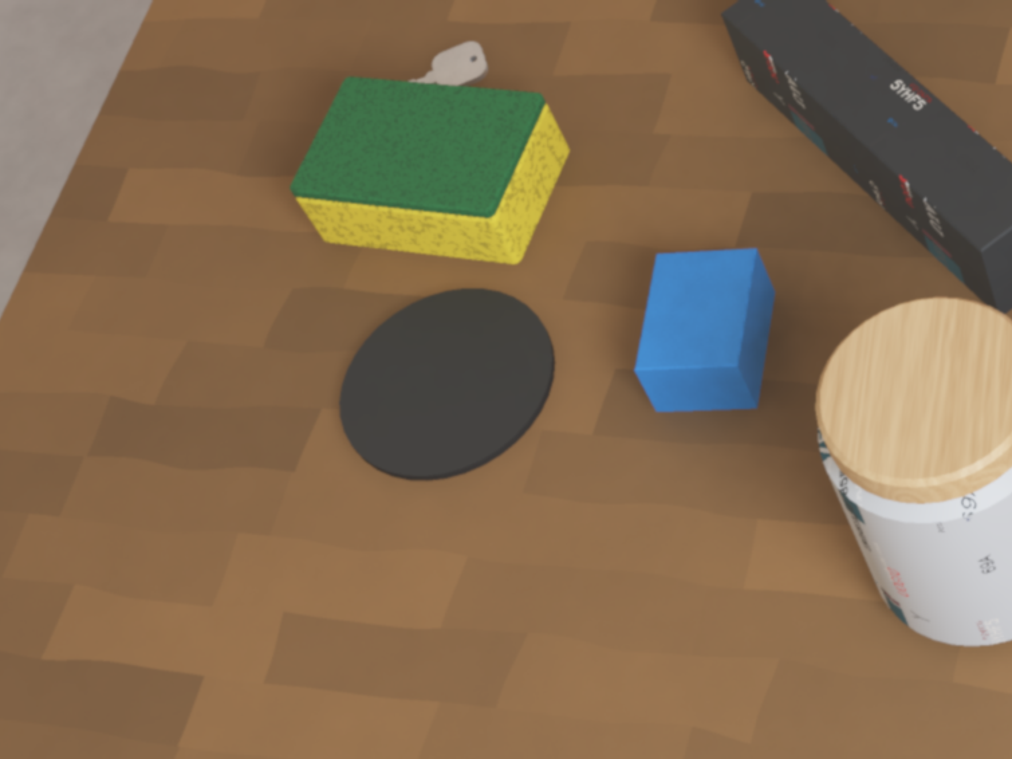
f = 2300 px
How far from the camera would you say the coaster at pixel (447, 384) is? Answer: 99.6 centimeters
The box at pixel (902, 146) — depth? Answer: 94.5 centimeters
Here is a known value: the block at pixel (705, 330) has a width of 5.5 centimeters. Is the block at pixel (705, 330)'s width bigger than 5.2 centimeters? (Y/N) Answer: Y
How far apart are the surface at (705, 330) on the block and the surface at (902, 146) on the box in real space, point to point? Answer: 11.8 centimeters
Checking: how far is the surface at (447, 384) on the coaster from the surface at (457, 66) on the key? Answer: 20.1 centimeters
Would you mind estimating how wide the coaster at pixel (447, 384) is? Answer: 10.4 centimeters
